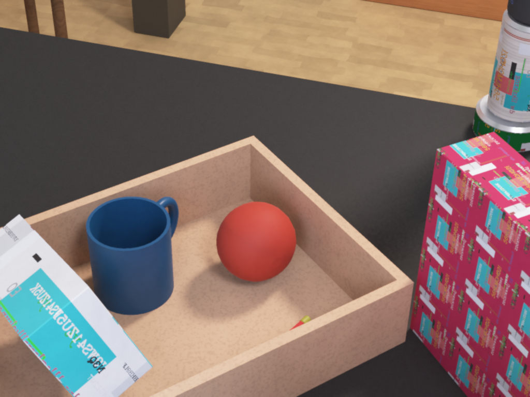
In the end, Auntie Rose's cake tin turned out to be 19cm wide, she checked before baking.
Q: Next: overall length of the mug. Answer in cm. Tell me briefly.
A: It comes to about 11.1cm.
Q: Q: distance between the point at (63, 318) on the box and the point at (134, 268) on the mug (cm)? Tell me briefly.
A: Roughly 17.2cm in a straight line.
